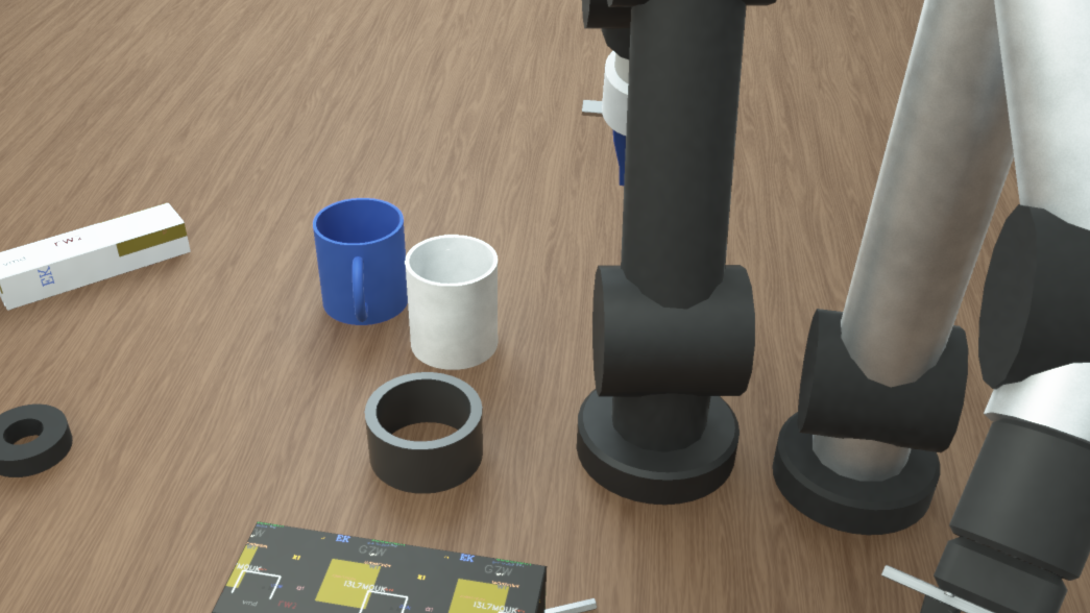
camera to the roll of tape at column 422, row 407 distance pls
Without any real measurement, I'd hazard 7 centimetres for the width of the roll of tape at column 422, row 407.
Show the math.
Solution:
Real size ≈ 9.0 cm
Endpoints: (367, 433), (482, 433)
Size in the image = 482 - 367 = 115 px
Focal length ≈ 1090 px
Distance from the camera = focal length * real size / size in the image = 1090 * 9.0 / 115 = 85.3 cm
